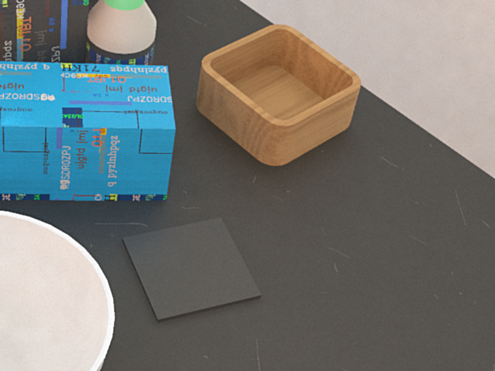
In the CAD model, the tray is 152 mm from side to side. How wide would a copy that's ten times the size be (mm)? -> 1520
